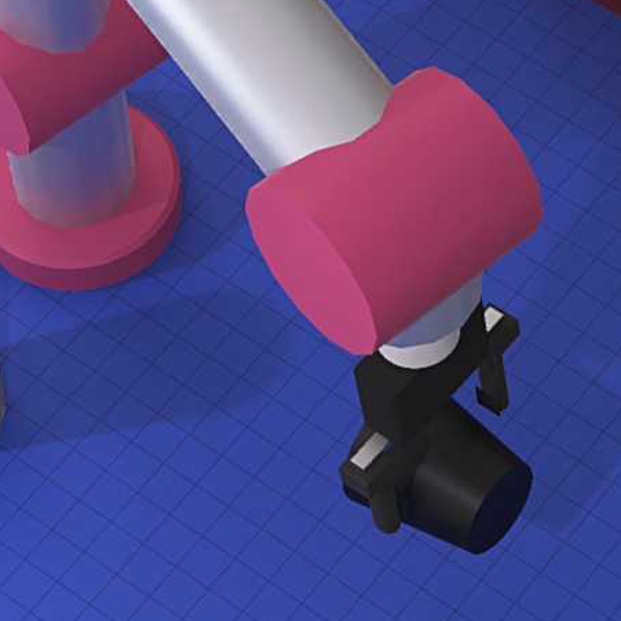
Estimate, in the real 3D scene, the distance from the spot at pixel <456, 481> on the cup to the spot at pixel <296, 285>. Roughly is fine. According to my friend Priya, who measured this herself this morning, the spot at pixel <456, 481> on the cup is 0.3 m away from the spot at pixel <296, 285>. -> 0.3 m.
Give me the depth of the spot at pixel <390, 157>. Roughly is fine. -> Roughly 2.3 m.
